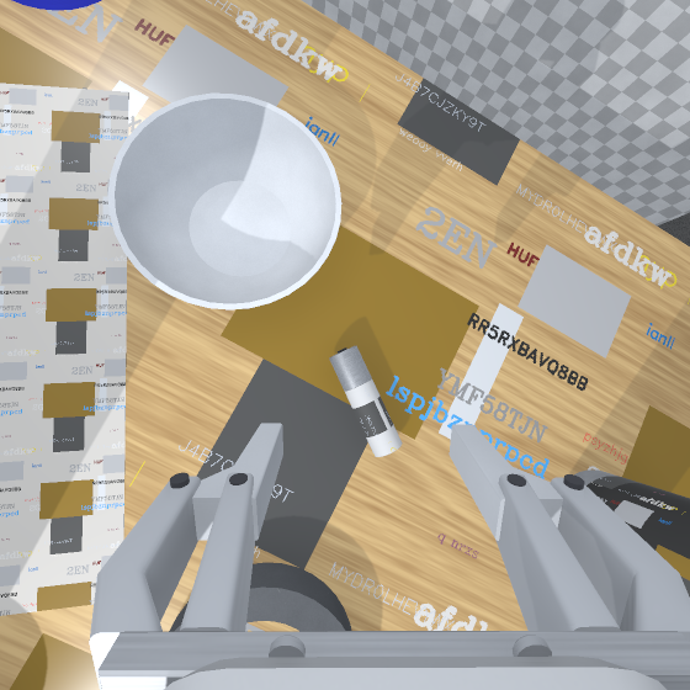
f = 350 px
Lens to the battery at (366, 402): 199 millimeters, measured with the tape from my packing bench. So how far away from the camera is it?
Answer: 199 millimeters
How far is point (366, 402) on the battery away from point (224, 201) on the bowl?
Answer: ~148 millimeters
